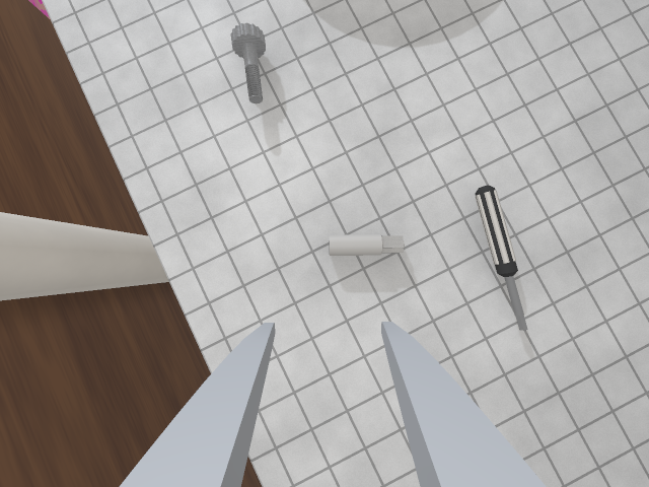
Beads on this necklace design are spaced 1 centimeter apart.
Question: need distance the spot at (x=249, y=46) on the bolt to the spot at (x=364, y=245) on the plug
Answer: 16.3 centimeters

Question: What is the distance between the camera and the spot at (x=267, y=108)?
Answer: 21.3 centimeters

